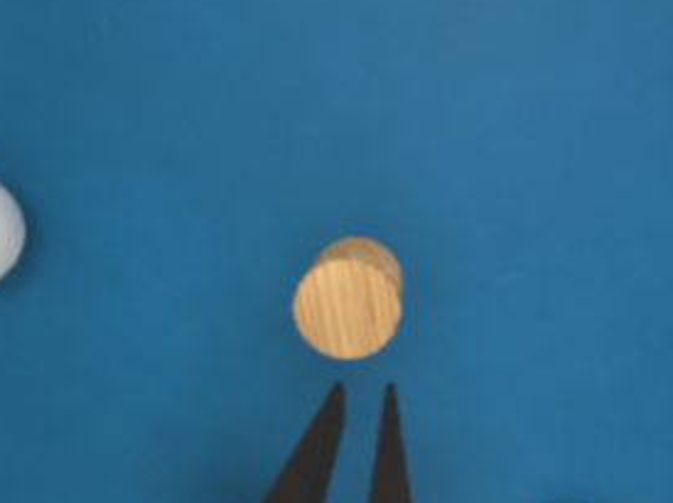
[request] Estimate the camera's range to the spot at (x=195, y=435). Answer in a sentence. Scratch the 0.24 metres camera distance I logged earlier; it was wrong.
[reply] Measured from the camera, the spot at (x=195, y=435) is 0.324 metres away.
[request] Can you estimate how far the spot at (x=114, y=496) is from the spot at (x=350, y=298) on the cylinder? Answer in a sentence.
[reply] Measured point to point, the spot at (x=350, y=298) on the cylinder and the spot at (x=114, y=496) are 0.19 metres apart.
